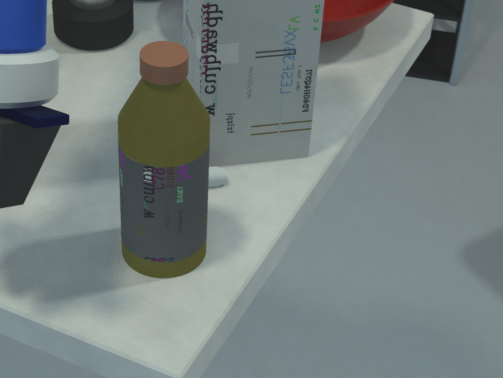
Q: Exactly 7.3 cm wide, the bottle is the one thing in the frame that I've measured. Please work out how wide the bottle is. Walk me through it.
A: Real size: about 7.3 cm (as stated)
Answer: 7.3 cm
